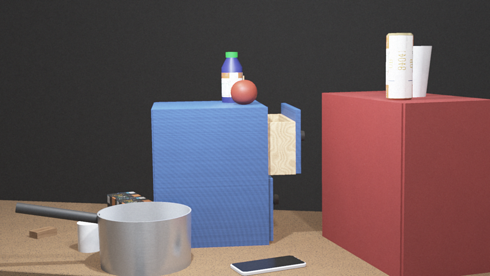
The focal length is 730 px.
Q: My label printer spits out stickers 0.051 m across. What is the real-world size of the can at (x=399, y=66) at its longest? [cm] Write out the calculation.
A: Depth ≈ 145.4 cm
Edge pixels: (399, 33), (399, 100)
Span in the image = 100 − 33 = 67 px
Actual span = depth × span in the image / focal length = 145.4 × 67 / 730 = 13.3 cm
